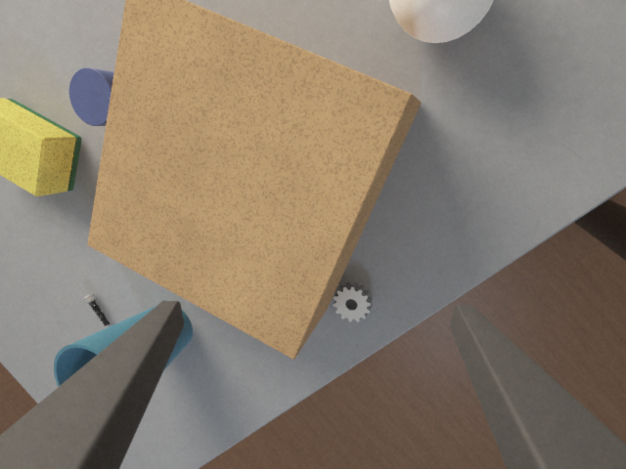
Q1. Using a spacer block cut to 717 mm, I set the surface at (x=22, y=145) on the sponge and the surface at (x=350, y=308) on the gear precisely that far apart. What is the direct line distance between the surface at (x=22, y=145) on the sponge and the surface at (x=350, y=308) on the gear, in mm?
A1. 717 mm

